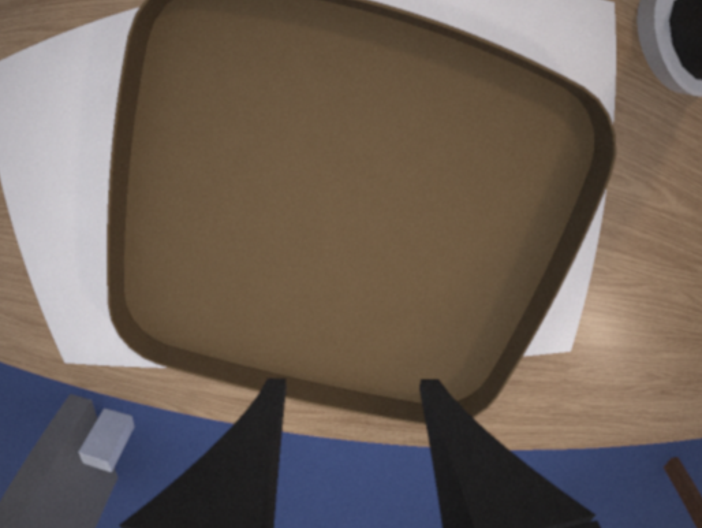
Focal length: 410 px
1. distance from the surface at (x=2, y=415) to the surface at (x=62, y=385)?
approx. 66.7 cm
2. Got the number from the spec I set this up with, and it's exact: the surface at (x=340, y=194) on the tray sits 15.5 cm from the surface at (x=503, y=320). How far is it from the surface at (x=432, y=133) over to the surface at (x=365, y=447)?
approx. 138.7 cm
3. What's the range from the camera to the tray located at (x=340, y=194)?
approx. 25.1 cm
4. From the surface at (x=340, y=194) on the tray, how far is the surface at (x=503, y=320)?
15.5 cm
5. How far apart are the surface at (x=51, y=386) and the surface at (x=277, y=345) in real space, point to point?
approx. 159.8 cm
